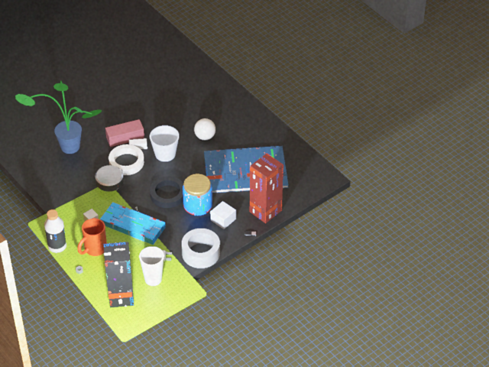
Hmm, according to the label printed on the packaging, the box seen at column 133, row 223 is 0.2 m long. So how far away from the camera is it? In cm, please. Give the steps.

Physical size = 20.0 cm (from the question)
Edge pixels: (105, 212), (160, 234)
Apparent size = sqrt((160 - 105)**2 + (234 - 212)**2) = 59 px
Focal length ~ 1370 px
Depth = focal length * physical size / apparent size = 1370 * 20.0 / 59 = 464.4 cm
